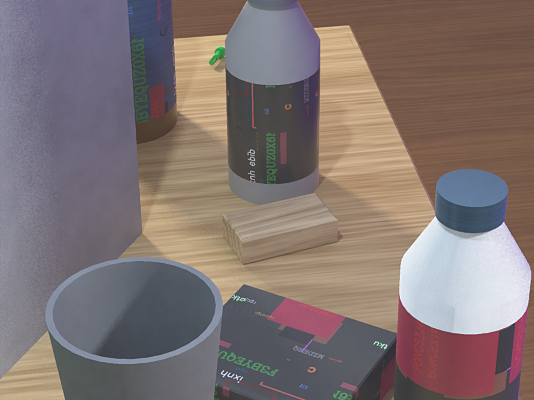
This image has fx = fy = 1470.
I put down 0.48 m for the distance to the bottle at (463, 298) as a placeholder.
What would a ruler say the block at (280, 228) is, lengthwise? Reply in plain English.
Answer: Along its longest axis, the block at (280, 228) measures 0.06 m.
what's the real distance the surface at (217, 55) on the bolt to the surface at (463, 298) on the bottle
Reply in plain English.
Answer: The vector from the surface at (217, 55) on the bolt to the surface at (463, 298) on the bottle has a length of 0.435 m.
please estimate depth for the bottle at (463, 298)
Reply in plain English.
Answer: The z-distance from the camera to the bottle at (463, 298) is 0.618 m.
